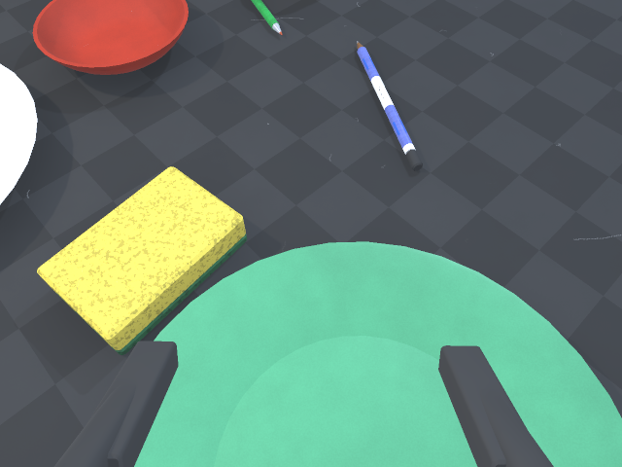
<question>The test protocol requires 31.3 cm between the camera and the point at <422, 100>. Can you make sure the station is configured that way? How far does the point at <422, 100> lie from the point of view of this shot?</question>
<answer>roughly 37.5 cm</answer>
